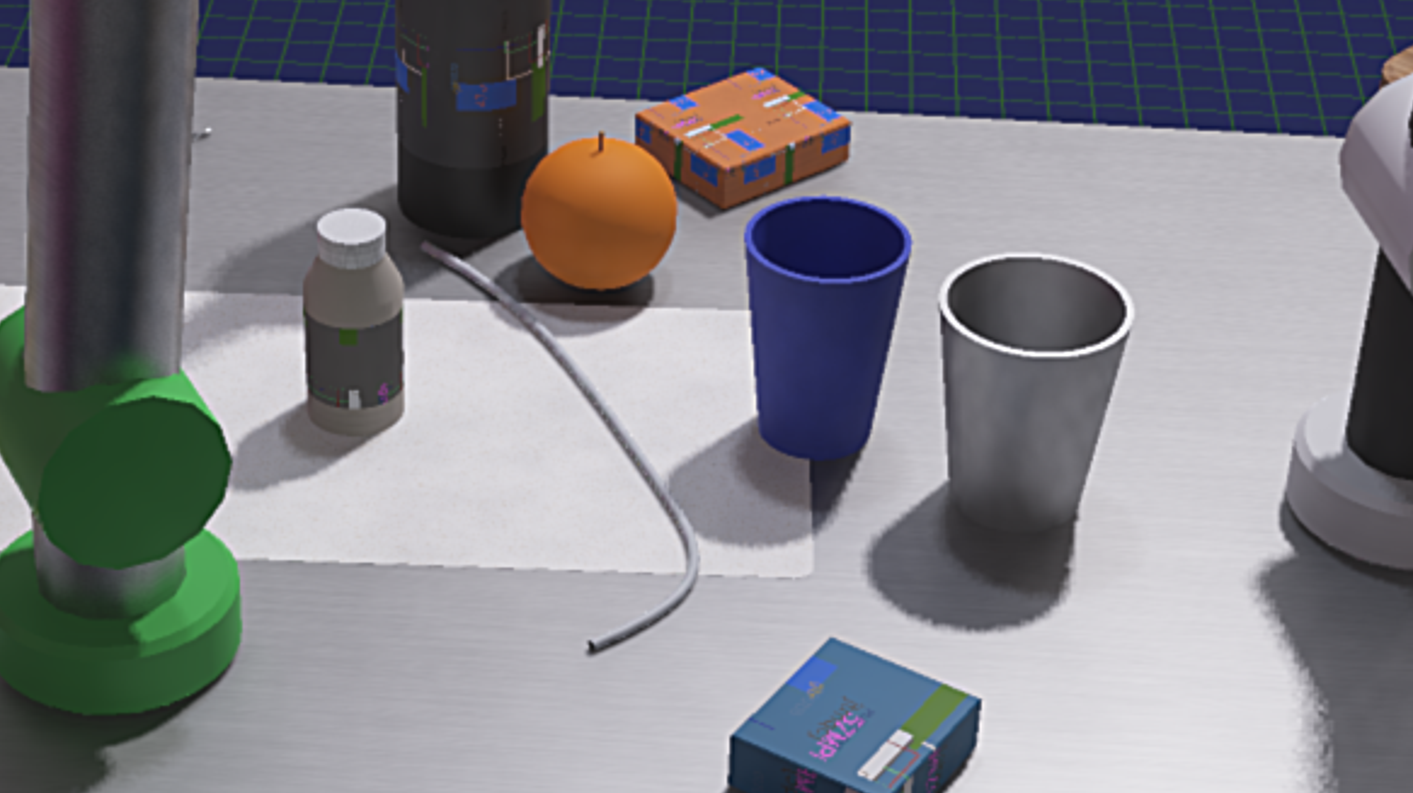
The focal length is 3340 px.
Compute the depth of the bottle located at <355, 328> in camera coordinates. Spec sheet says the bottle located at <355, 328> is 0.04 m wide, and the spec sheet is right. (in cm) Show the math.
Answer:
Actual size = 4.0 cm (as stated)
Endpoints: (304, 322), (403, 322)
Size in pixels = 403 - 304 = 99 px
Depth = focal length × actual size / size in pixels = 3340 × 4.0 / 99 = 134.9 cm
